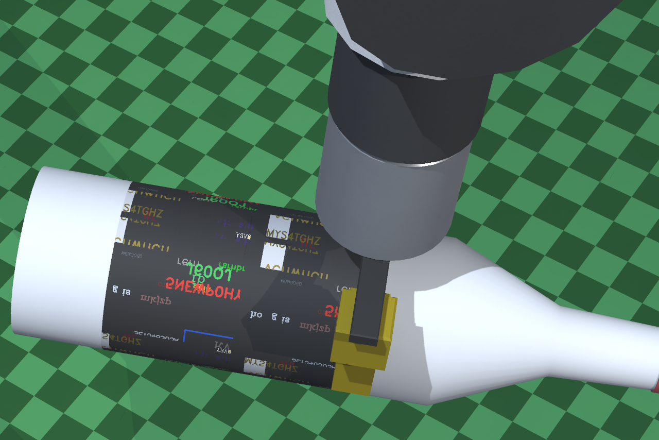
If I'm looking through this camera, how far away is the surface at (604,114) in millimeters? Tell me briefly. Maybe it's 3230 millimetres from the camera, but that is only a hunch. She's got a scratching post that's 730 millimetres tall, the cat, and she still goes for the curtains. The depth of the surface at (604,114) is 2552 millimetres.
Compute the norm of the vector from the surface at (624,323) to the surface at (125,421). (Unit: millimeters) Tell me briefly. The Euclidean distance from the surface at (624,323) to the surface at (125,421) measures 1454 millimetres.
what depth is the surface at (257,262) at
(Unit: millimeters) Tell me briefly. The depth of the surface at (257,262) is 891 millimetres.
